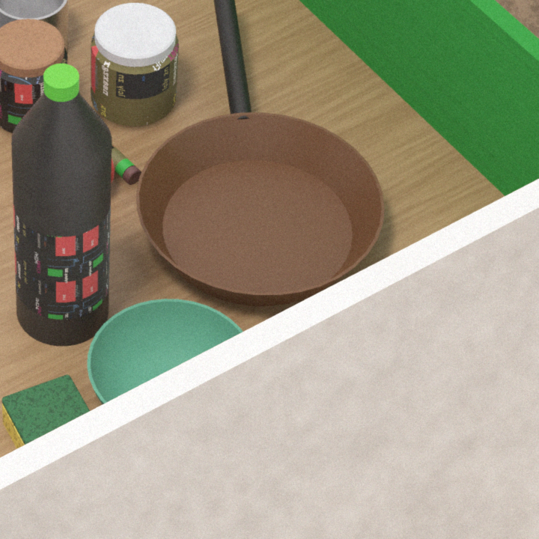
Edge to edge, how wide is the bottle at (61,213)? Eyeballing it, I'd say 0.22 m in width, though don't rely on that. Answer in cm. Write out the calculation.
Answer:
Depth ~ 195.3 cm
Edges: (13, 205), (110, 205)
Span in the image = 110 - 13 = 97 px
Focal length ~ 2200 px
Actual span = depth * span in the image / focal length = 195.3 * 97 / 2200 = 8.6 cm
